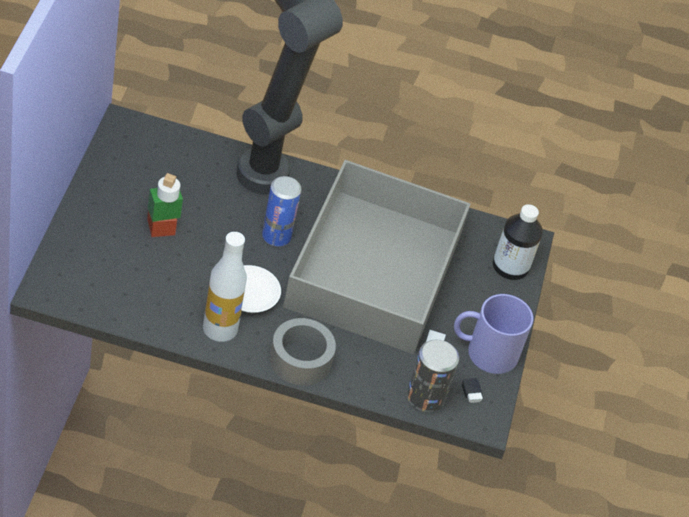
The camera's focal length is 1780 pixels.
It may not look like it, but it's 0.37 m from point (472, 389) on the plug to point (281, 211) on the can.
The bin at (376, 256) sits 2.6 m from the camera.
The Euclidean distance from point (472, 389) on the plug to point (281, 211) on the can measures 0.37 m.
